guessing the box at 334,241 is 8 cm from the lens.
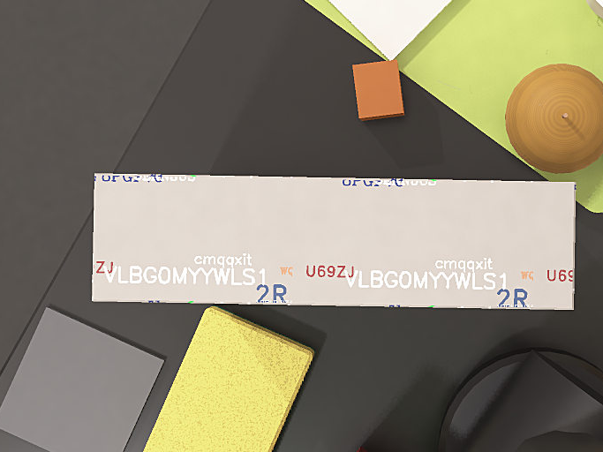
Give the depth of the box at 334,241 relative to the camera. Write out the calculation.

Physical size: about 19.6 cm
Edges: (94, 237), (574, 246)
Size in the image = sqrt((574 - 94)^2 + (246 - 237)^2) = 480 px
Focal length: about 1600 px
Distance = focal length * physical size / size in the image = 1600 * 19.6 / 480 = 65.3 cm
